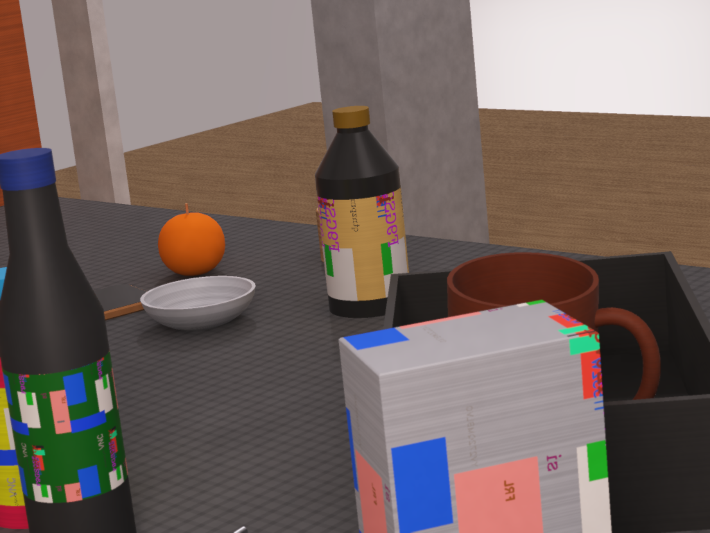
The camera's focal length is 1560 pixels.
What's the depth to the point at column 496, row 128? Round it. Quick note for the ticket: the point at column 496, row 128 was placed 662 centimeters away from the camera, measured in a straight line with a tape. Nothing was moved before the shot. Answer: 662 centimeters.
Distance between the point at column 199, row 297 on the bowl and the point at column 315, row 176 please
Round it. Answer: 17 centimeters.
